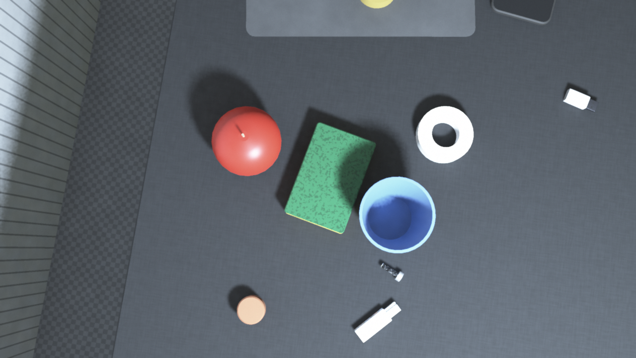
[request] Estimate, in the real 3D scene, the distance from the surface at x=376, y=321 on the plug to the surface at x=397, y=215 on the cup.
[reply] 4.8 inches or so.
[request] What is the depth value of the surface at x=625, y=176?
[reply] I'd estimate 32.7 inches.
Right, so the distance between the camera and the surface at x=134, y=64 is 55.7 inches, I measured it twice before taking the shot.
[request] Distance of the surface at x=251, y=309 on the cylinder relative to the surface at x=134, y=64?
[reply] Straight line: 32.3 inches.
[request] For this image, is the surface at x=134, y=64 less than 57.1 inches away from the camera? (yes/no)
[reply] yes
